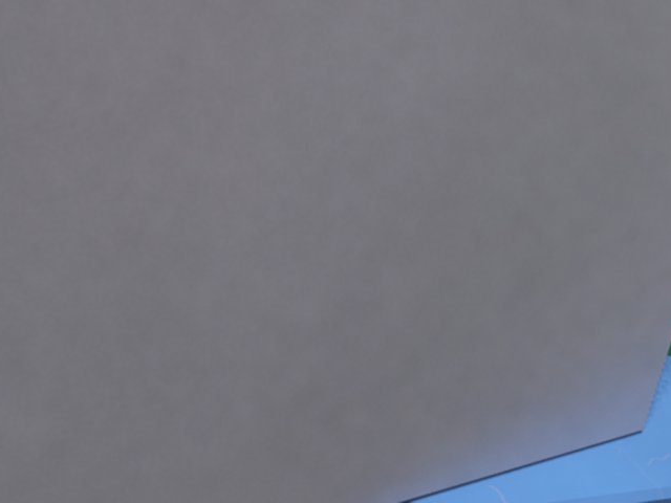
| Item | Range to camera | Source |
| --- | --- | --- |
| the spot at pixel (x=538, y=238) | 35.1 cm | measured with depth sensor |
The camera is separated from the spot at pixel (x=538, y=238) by 35.1 cm.
